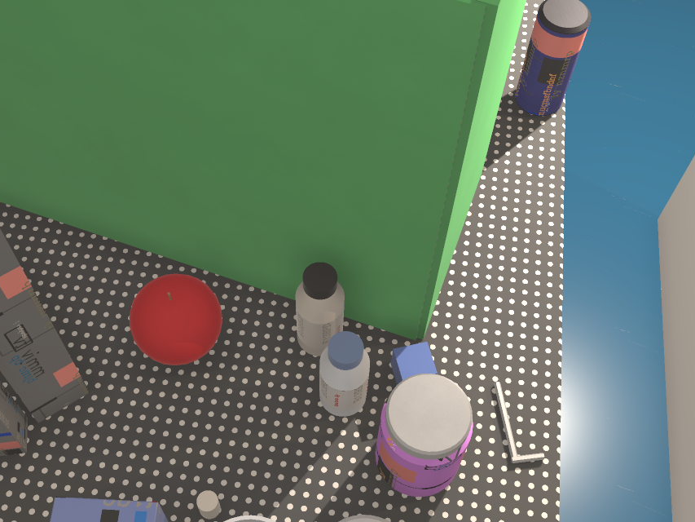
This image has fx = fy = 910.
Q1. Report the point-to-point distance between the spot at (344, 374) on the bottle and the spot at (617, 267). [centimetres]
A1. 101.2

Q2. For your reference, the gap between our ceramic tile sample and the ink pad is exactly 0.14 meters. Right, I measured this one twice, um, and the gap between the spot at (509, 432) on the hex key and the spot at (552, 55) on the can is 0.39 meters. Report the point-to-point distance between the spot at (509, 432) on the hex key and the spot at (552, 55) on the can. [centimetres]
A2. 39

